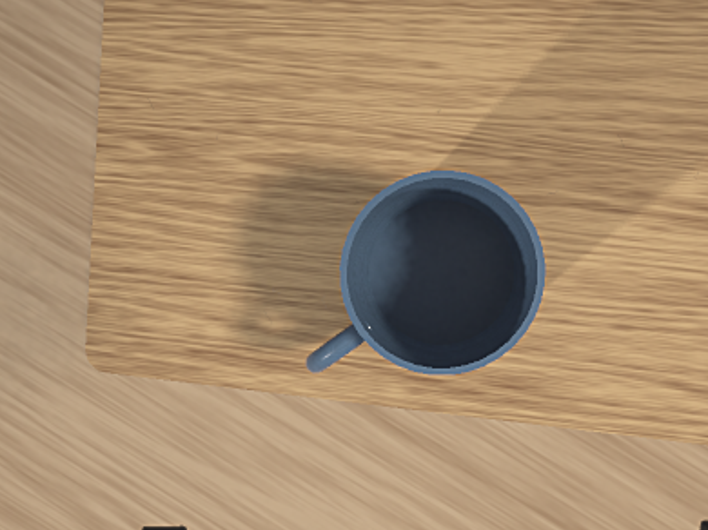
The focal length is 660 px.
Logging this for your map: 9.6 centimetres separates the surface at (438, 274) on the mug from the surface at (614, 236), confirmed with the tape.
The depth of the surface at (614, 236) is 35.4 centimetres.
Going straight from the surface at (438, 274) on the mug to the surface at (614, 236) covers 9.6 centimetres.
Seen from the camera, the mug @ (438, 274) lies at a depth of 36.3 centimetres.
